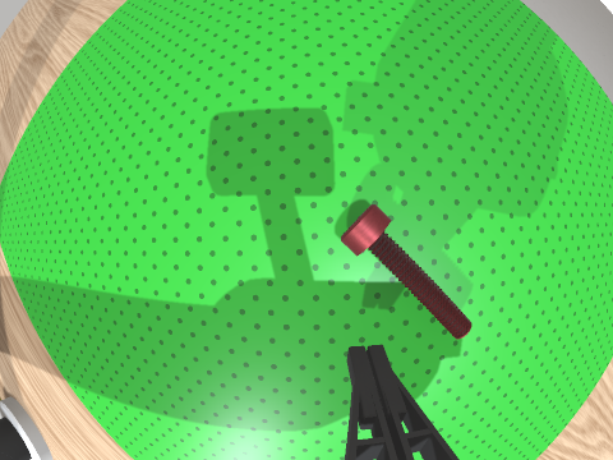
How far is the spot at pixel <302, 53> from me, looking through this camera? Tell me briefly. 116 millimetres from the camera.
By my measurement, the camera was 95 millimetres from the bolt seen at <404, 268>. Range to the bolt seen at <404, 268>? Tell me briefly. I'll go with the given 95 millimetres.
